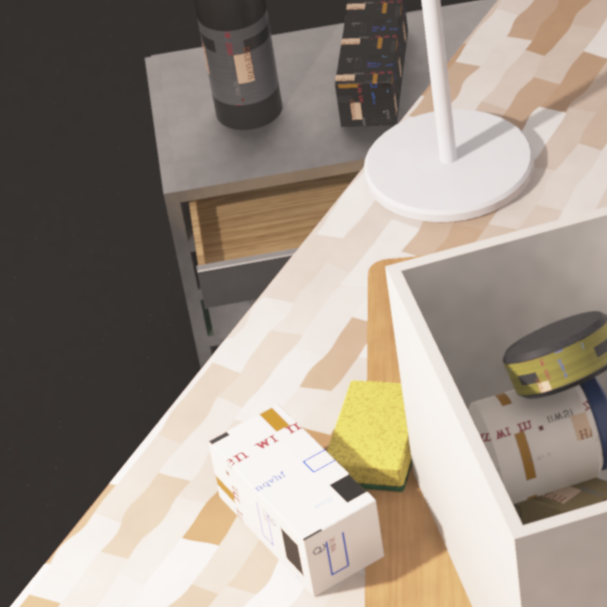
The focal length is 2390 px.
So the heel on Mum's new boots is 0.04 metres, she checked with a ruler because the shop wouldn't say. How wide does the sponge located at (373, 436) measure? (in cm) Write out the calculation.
Depth ≈ 192.3 cm
Opposite edges: (332, 432), (408, 438)
Size in pixels = √((408 - 332)² + (438 - 432)²) = 76 px
True size = depth × size in pixels / focal length = 192.3 × 76 / 2390 = 6.1 cm
